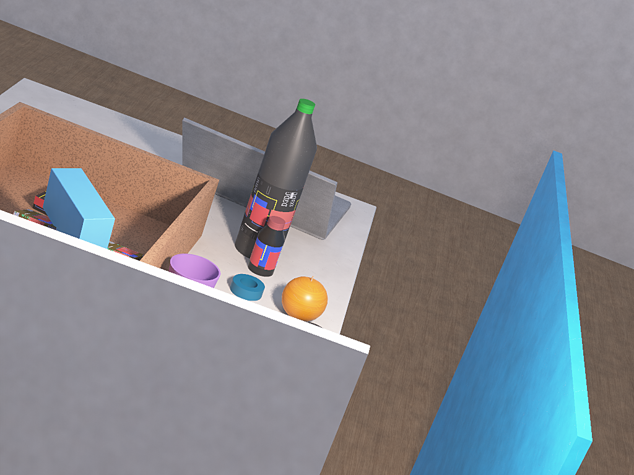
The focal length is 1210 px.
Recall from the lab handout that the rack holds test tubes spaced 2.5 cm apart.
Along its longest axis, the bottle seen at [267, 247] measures 11 cm.
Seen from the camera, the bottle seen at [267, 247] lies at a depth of 217 cm.
